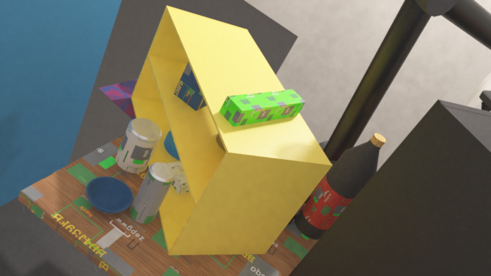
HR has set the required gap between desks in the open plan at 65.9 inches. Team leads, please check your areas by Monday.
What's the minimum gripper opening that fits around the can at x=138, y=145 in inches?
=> 2.8 inches
